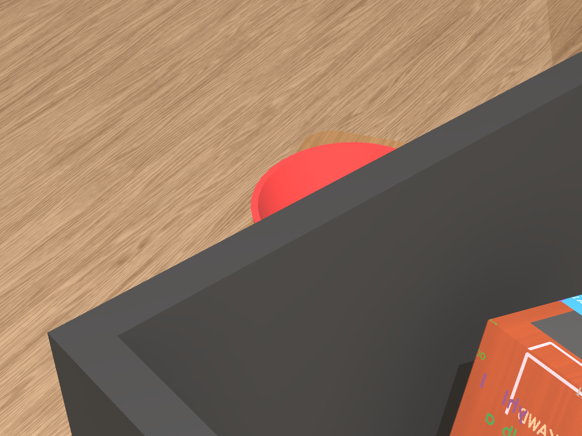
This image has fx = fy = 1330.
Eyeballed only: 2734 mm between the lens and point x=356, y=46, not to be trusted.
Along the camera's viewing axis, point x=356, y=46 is 2367 mm out.
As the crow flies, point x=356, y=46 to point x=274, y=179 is 1811 mm.
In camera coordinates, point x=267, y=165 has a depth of 2107 mm.
